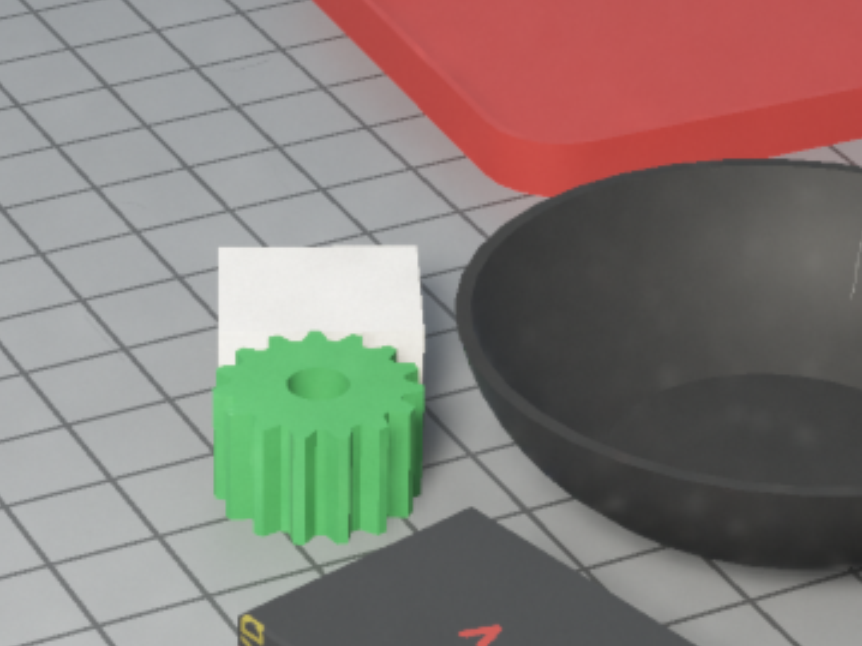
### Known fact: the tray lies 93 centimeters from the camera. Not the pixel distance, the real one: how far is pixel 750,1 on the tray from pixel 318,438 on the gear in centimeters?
26.3 centimeters

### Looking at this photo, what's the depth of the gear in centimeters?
72.3 centimeters

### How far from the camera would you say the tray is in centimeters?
93 centimeters

